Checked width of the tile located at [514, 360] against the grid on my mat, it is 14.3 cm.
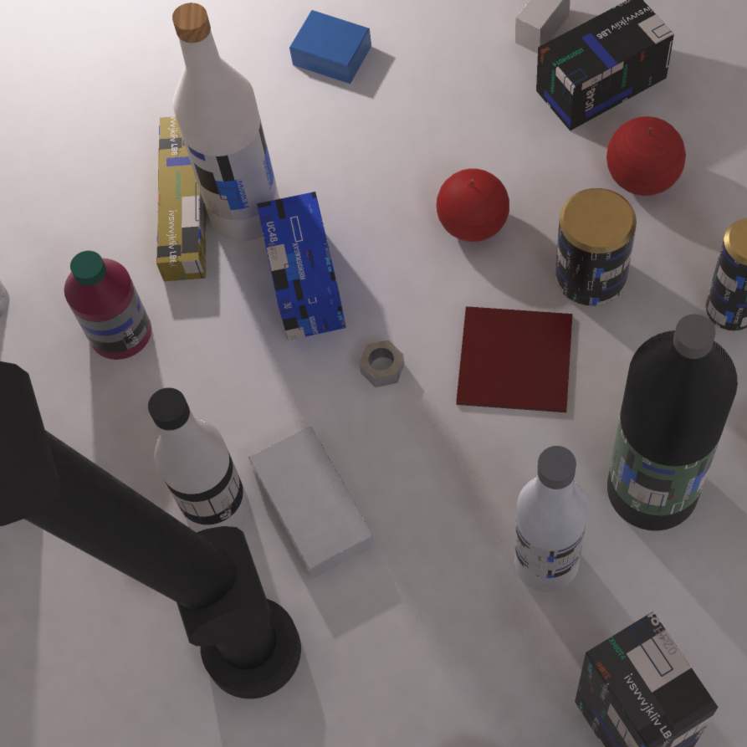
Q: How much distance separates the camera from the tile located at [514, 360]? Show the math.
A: Real size ≈ 14.3 cm (given)
Edge pixels: (461, 355), (569, 363)
Size in pixels = √((569 − 461)² + (363 − 355)²) = 108 px
Focal length ≈ 1390 px
Distance from the camera = focal length × real size / size in pixels = 1390 × 14.3 / 108 = 184.0 cm
